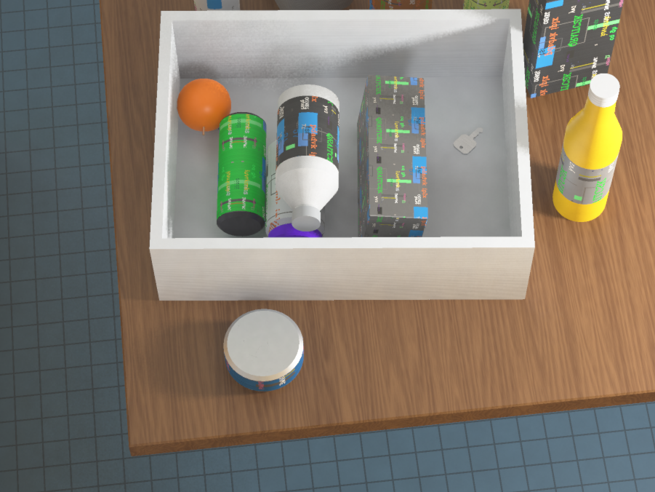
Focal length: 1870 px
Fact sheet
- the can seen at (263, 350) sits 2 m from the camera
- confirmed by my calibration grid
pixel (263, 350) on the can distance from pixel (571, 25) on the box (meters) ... 0.5
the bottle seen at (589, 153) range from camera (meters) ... 1.99
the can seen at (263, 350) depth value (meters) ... 2
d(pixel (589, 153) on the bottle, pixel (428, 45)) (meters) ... 0.26
